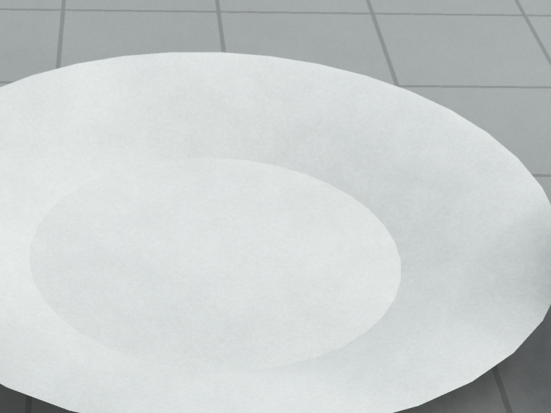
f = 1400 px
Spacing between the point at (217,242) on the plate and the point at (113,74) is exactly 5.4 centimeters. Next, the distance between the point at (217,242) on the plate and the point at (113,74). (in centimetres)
5.4 centimeters, going by the figure you gave.
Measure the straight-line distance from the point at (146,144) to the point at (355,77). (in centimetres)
4.7 centimeters
